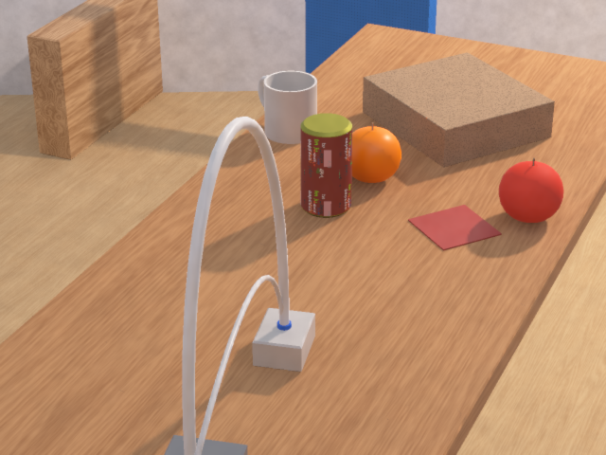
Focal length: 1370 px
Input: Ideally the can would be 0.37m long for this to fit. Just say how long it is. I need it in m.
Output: Around 0.13m, longest side.
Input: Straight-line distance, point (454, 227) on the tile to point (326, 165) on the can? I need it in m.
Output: Somewhere around 0.18m.
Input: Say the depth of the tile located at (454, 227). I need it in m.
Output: Looks like 1.75m.
